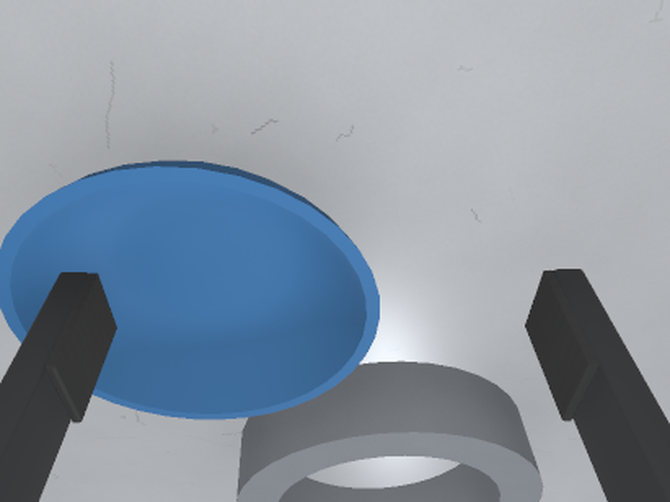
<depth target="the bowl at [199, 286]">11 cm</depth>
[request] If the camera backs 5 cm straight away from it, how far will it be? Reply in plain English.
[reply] That would be 16 cm.
